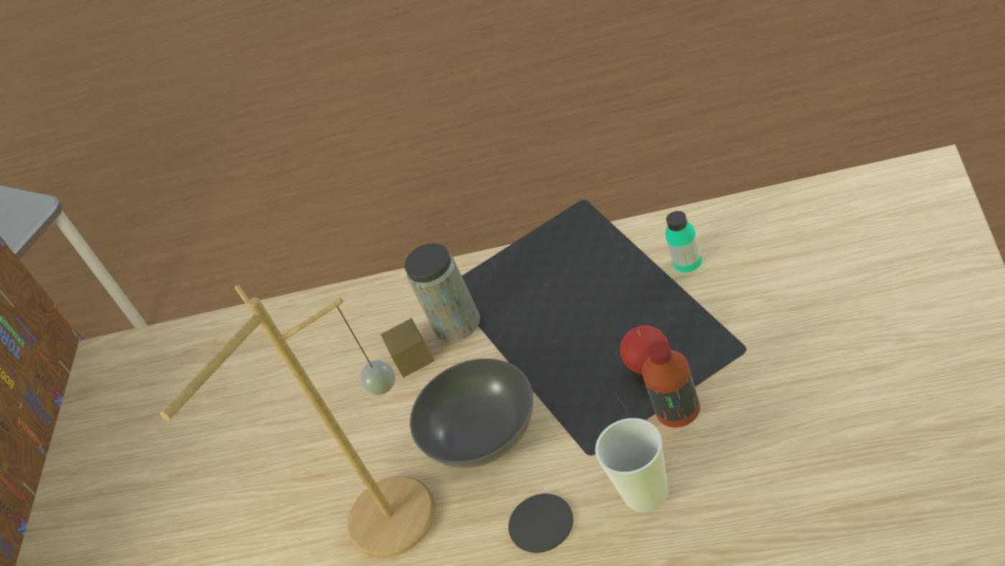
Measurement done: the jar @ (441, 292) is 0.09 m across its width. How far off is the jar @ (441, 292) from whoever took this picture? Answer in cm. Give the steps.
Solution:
True span = 9.0 cm (from the question)
Opposite edges: (420, 303), (464, 281)
Span in pixels = √((464 - 420)² + (303 - 281)²) = 49 px
Focal length ≈ 1280 px
Depth = focal length · true span / span in pixels = 1280 · 9.0 / 49 = 235.1 cm
